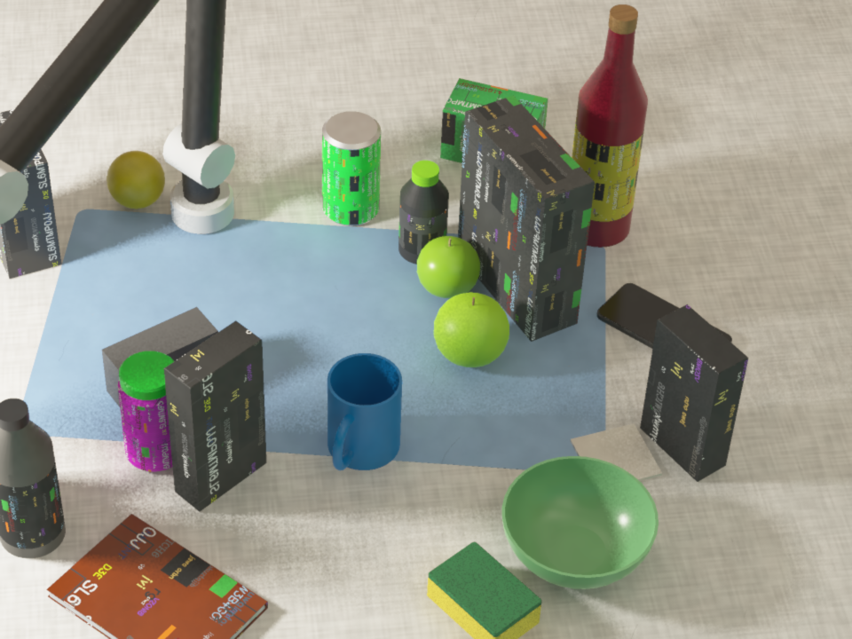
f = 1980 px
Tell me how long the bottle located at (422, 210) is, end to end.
The span of the bottle located at (422, 210) along its longest direction is 0.3 feet.
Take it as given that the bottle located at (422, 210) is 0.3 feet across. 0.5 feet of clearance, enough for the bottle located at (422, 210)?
Yes.
